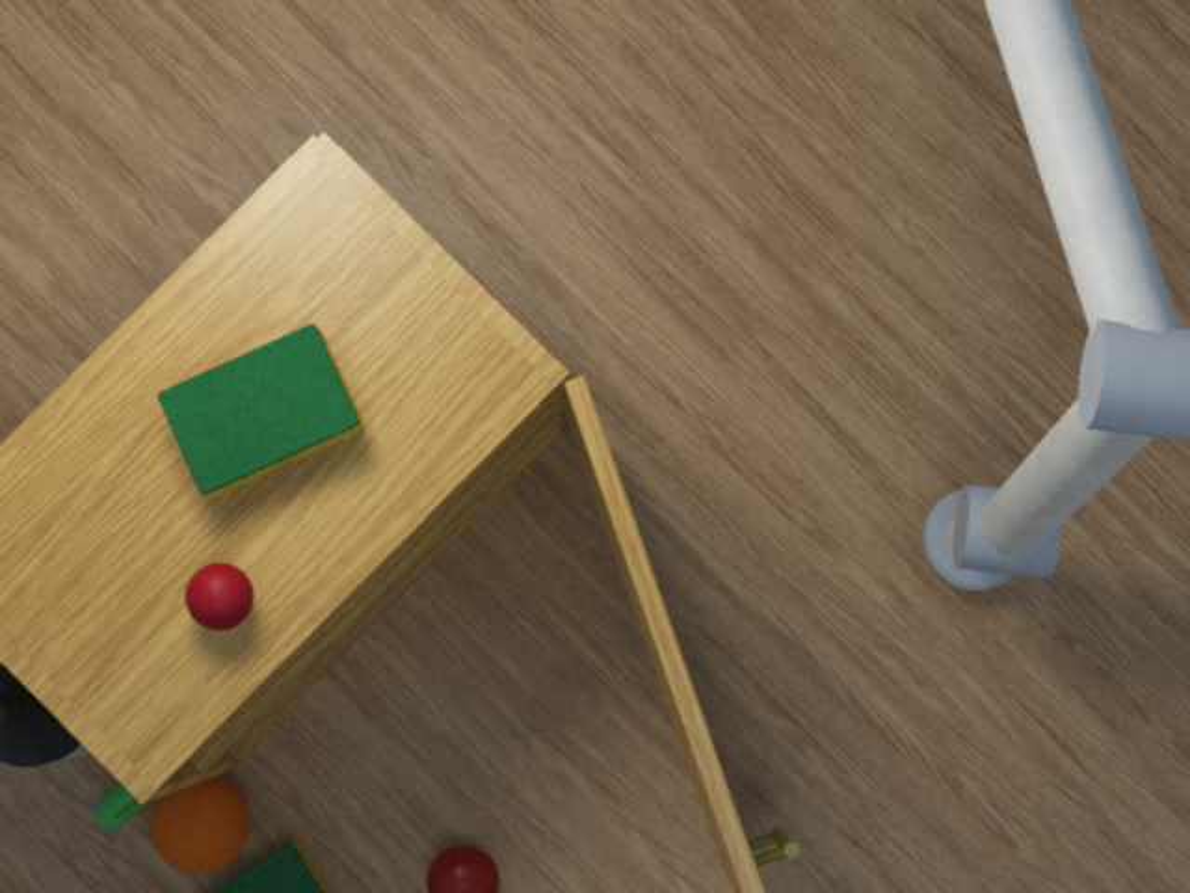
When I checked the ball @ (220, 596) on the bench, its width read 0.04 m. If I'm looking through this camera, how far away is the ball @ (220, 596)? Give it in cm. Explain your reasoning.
Actual size = 4.0 cm (as stated)
Edge pixels: (186, 596), (253, 596)
Apparent size = 253 - 186 = 67 px
Focal length ~ 2140 px
Depth = focal length * actual size / apparent size = 2140 * 4.0 / 67 = 127.8 cm
